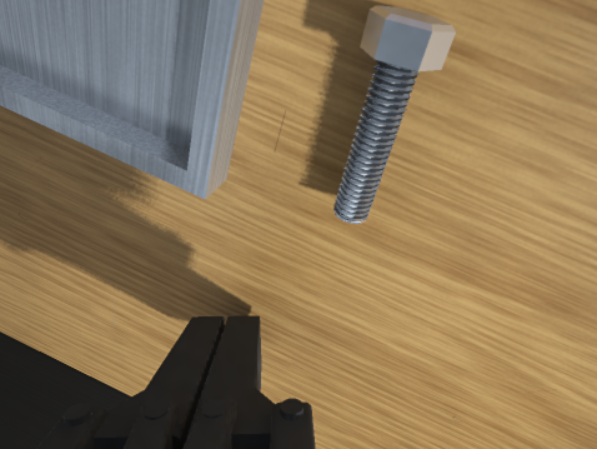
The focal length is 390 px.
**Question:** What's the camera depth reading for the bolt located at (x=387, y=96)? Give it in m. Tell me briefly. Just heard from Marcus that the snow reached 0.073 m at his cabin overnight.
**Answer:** Around 0.067 m.

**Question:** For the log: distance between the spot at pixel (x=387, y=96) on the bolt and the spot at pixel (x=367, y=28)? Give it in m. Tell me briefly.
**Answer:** It's about 0.012 m.

